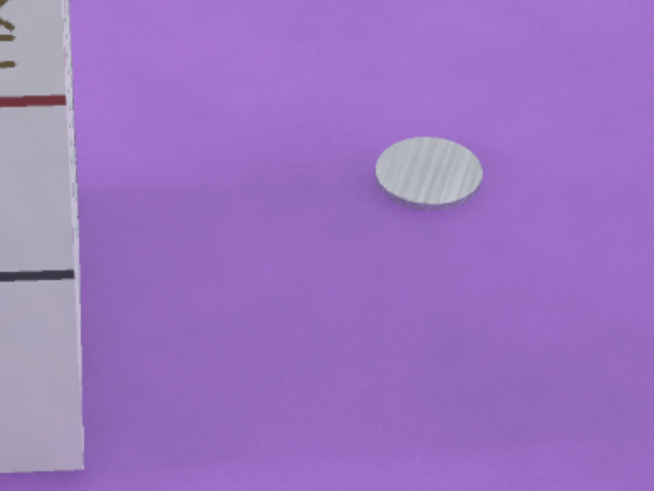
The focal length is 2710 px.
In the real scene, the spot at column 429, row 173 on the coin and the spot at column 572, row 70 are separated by 4.5 centimetres, point to point.
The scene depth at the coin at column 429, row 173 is 48 centimetres.
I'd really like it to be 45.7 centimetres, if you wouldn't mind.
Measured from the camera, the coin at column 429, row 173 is 48 centimetres away.
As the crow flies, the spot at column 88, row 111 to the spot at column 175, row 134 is 1.7 centimetres.
